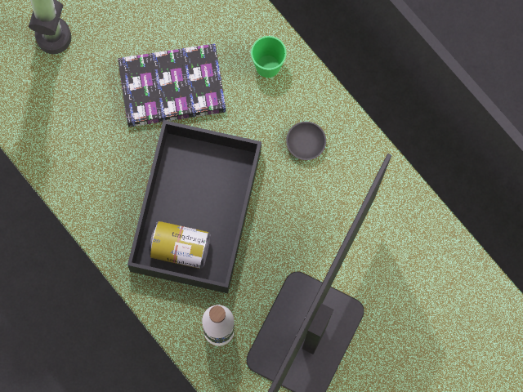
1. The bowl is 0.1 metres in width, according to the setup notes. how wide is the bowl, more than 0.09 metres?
Yes.
